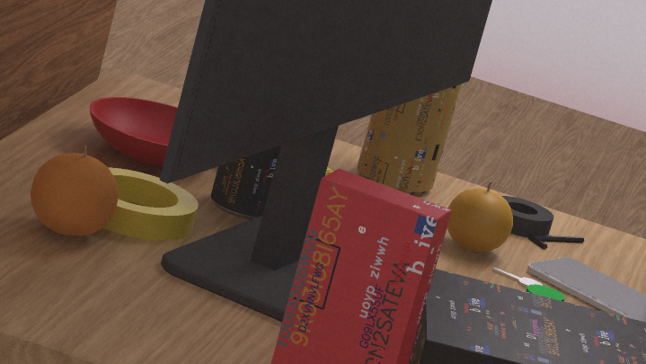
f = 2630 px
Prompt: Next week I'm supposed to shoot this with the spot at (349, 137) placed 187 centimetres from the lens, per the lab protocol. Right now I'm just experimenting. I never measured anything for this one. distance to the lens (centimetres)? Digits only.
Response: 620

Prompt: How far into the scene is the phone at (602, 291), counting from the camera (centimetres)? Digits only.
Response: 250

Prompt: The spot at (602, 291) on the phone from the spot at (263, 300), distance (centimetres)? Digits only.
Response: 41

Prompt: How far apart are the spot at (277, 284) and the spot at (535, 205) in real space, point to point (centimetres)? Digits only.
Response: 48

